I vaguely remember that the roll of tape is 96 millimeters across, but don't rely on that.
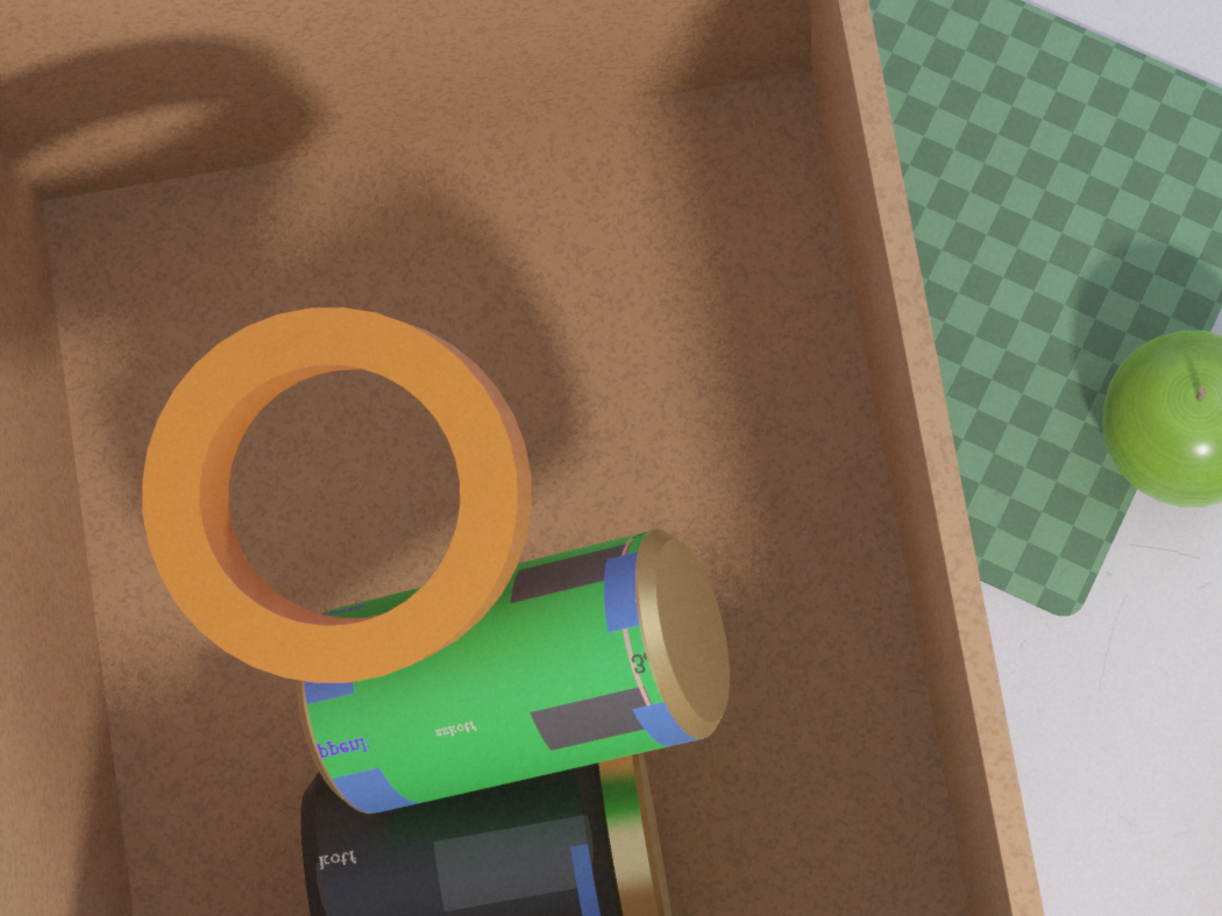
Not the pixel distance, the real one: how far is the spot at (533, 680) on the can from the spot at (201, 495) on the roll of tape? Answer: 115 millimeters.
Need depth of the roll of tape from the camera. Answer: 986 millimeters.
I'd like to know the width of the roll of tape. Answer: 112 millimeters.
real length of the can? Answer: 133 millimeters.
